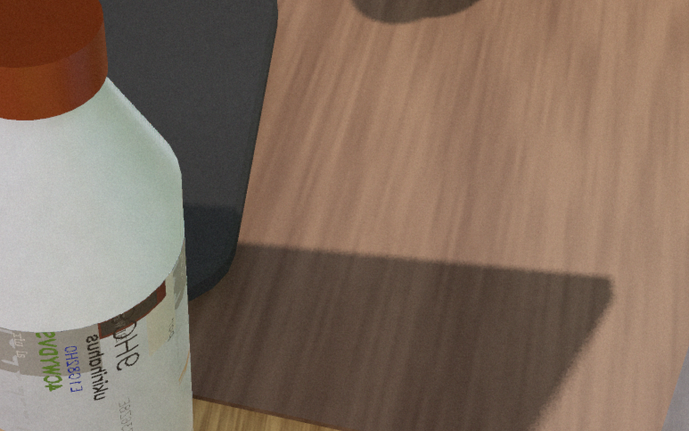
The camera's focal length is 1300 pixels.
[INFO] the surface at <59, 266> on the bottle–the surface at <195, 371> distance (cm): 12.2
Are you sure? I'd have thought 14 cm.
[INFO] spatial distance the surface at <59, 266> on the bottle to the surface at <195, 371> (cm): 12.2
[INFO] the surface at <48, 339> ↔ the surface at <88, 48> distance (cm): 6.6
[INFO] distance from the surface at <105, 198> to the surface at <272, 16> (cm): 23.2
